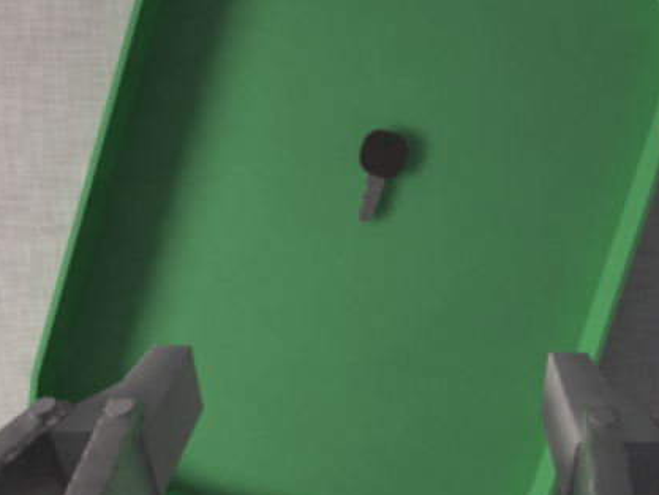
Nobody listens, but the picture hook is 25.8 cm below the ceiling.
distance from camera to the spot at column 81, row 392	27.3 cm
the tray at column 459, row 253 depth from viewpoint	26 cm
